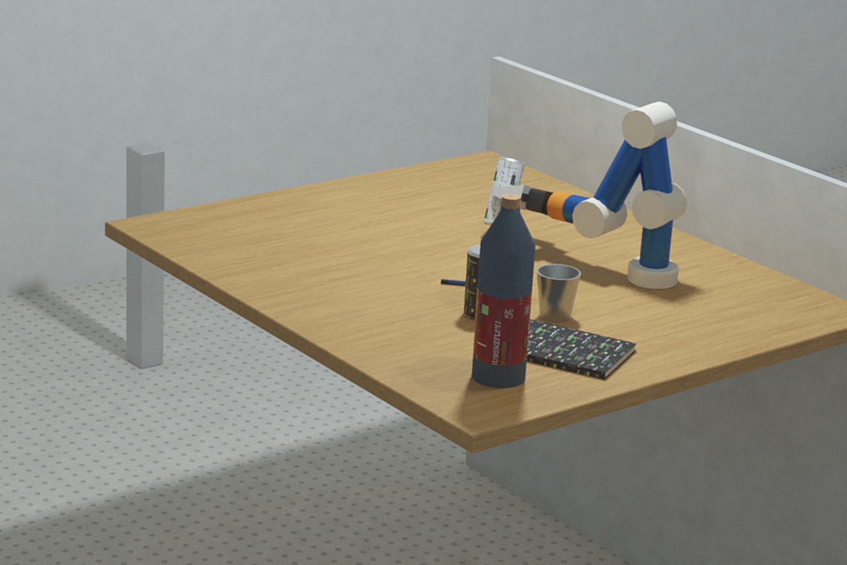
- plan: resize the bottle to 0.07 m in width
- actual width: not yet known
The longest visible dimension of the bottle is 0.32 m.
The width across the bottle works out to 0.09 m.
